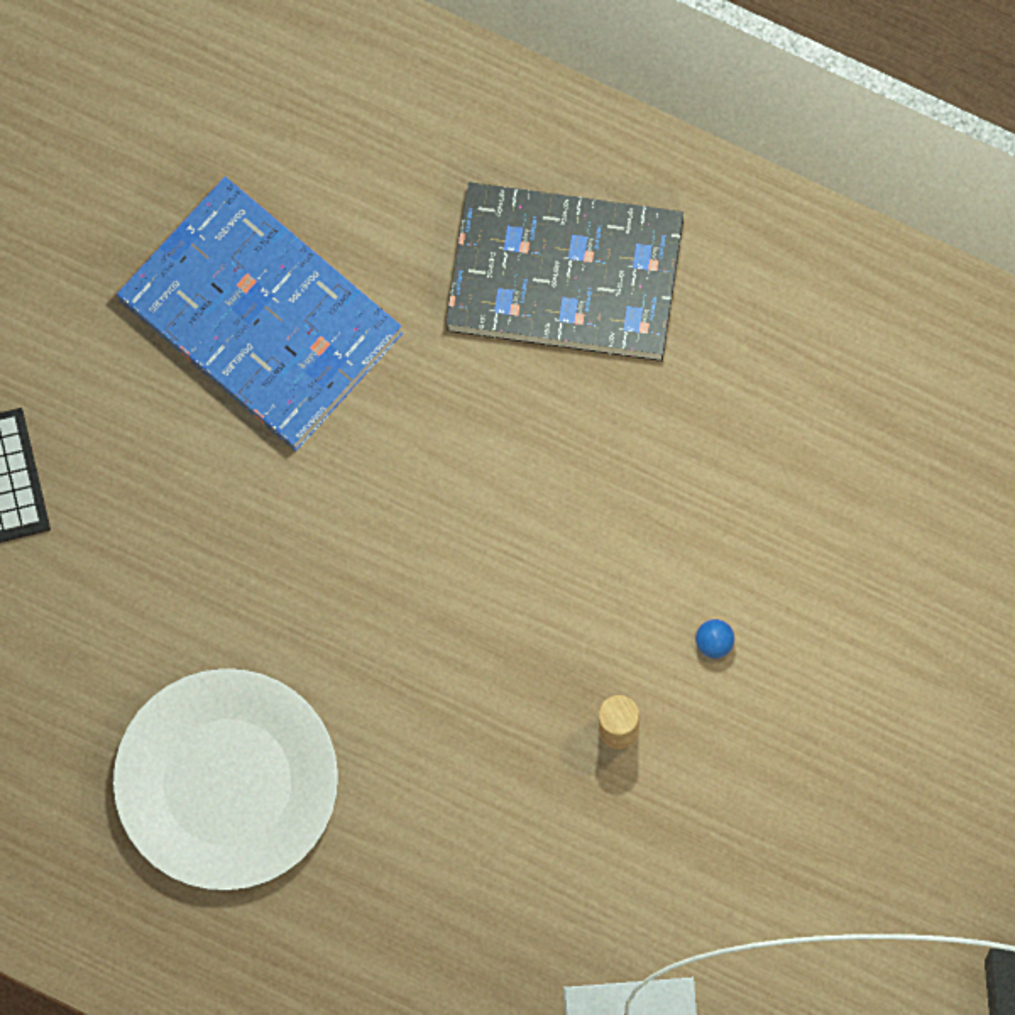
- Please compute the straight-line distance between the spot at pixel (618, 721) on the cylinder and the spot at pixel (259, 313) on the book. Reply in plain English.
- Around 0.57m, point to point.
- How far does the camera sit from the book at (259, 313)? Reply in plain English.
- 5.39m or so.
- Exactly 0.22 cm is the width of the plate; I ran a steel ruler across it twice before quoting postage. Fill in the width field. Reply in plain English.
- 0.22 cm can't be right. It looks like about 0.22m.
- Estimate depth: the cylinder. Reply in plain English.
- It's roughly 5.25m from the lens.
